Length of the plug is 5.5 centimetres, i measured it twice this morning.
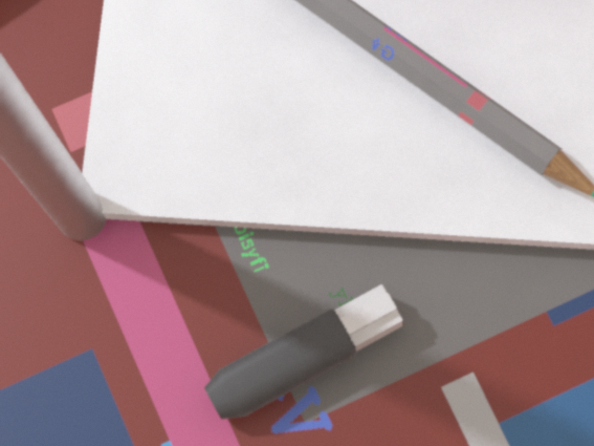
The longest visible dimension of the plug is 5.5 centimetres.
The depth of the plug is 38 centimetres.
